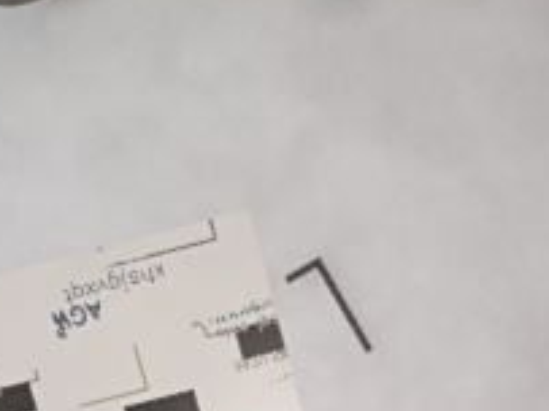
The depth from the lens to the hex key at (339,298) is 15.4 inches.
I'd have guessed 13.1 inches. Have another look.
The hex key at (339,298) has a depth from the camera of 15.4 inches.
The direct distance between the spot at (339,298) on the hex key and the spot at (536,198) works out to 5.2 inches.
